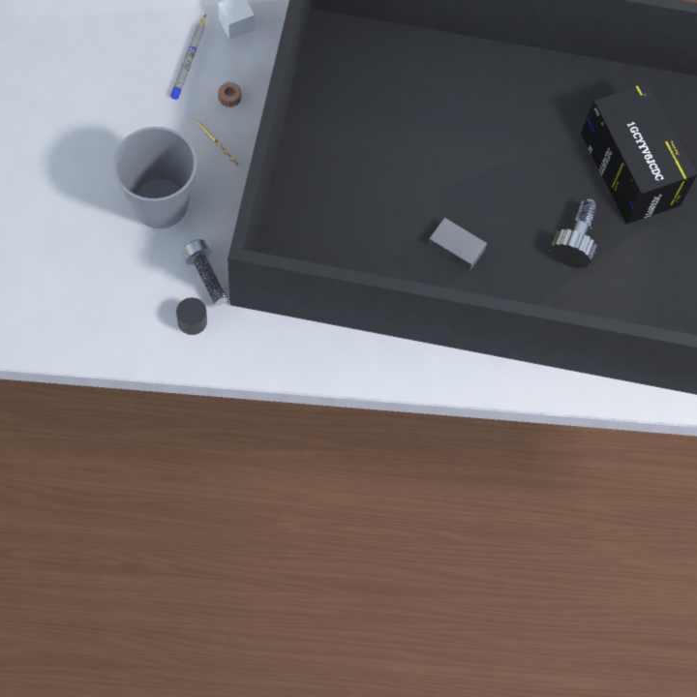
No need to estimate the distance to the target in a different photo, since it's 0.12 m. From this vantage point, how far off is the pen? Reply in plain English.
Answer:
The pen sits 1.78 m from the camera.
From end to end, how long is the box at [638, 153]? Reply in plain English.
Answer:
The overall length of the box at [638, 153] works out to 0.14 m.
